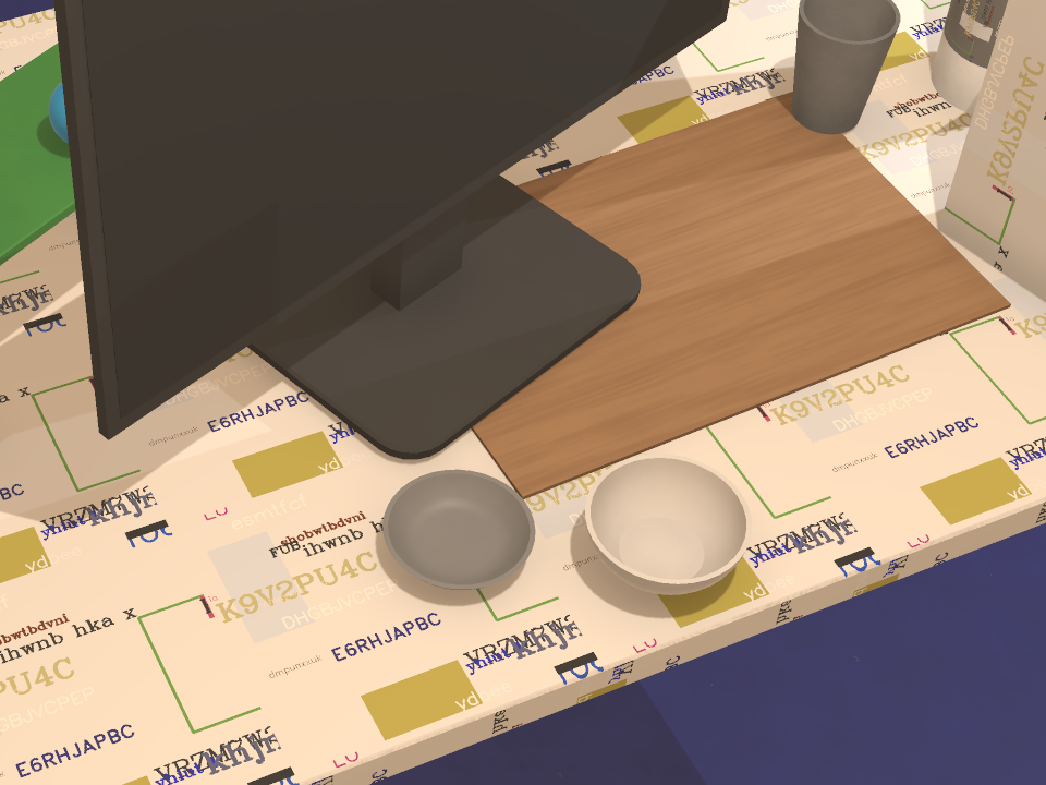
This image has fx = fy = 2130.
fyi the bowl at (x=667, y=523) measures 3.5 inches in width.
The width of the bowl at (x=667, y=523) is 3.5 inches.
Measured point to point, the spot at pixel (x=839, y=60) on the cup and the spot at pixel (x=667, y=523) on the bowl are 14.1 inches apart.
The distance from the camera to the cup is 53.4 inches.
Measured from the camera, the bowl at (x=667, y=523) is 46.7 inches away.
